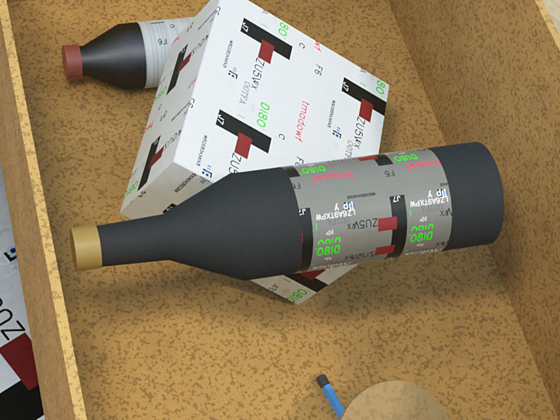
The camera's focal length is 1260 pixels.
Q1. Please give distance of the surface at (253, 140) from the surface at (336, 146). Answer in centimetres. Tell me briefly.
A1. About 8.1 cm apart.

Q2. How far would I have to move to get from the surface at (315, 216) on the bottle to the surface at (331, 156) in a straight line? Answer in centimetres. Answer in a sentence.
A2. That's roughly 14.1 cm.

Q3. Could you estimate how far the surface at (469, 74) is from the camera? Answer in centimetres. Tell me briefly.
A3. Approximately 108.2 cm.

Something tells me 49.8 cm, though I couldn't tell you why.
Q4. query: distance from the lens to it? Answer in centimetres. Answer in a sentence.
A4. That's 108.2 cm.

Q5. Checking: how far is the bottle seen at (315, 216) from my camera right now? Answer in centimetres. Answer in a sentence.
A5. I'd say 86.1 cm.

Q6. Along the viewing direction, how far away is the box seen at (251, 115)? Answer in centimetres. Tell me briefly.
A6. About 96.4 cm from the camera.

